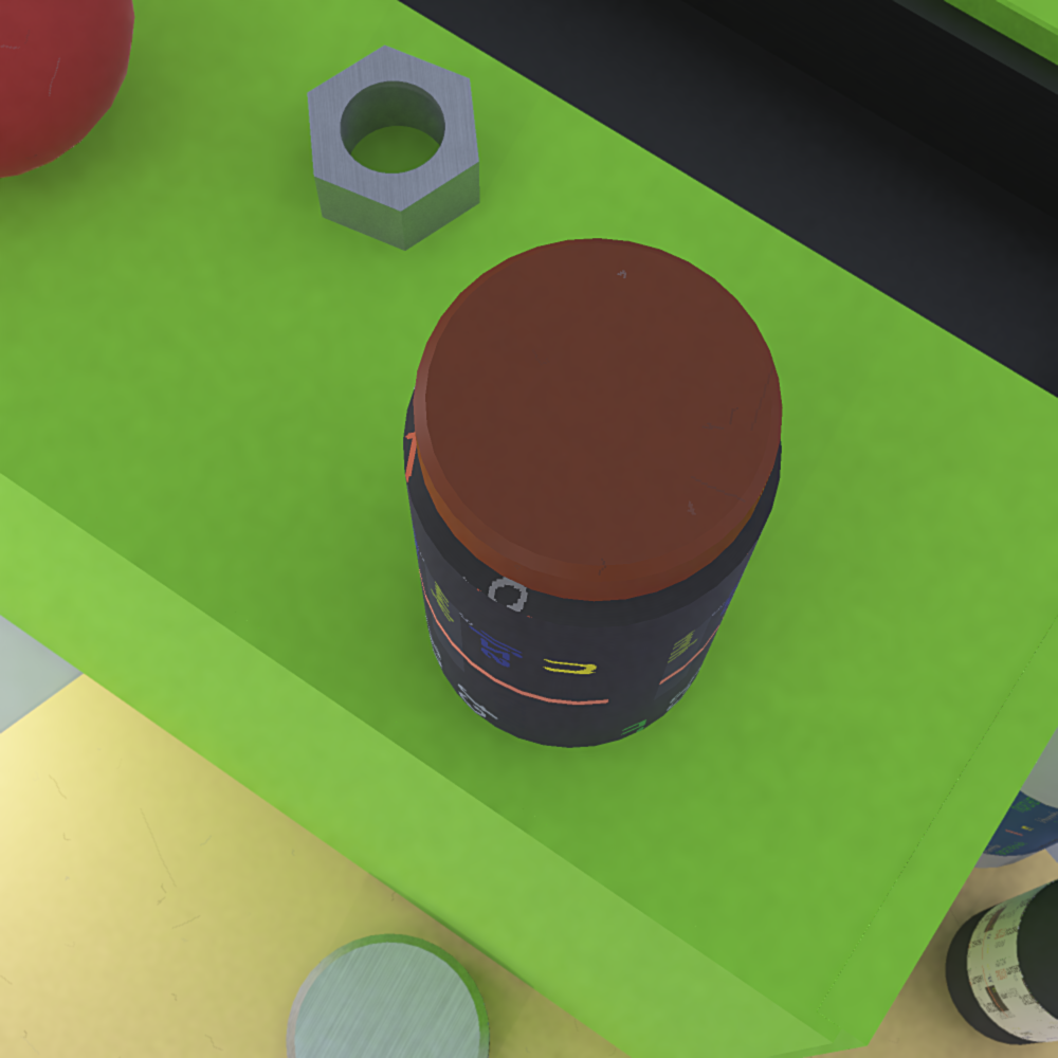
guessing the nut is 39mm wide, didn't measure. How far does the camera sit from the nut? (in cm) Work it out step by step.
Actual size ≈ 3.8 cm
Opposite edges: (312, 157), (475, 139)
Apparent size = √((475 − 312)² + (157 − 139)²) = 164 px
Focal length ≈ 1800 px
Depth = focal length × actual size ÷ apparent size = 1800 × 3.8 ÷ 164 = 41.7 cm
